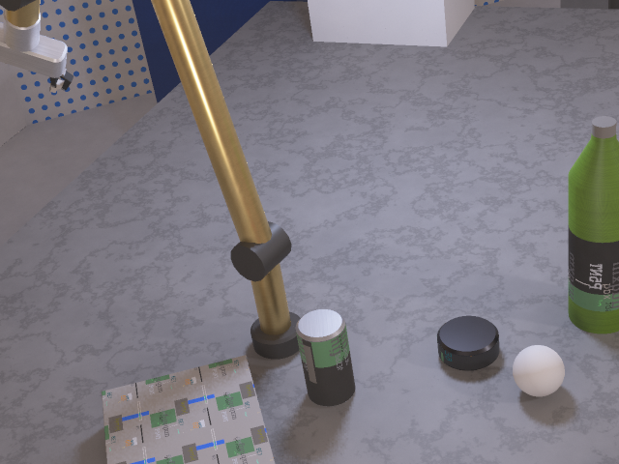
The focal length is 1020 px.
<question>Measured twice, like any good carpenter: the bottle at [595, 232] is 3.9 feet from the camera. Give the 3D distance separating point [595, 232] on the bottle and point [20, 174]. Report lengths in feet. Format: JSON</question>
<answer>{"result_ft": 7.4}</answer>
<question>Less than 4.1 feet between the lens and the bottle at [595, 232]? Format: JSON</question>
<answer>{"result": true}</answer>
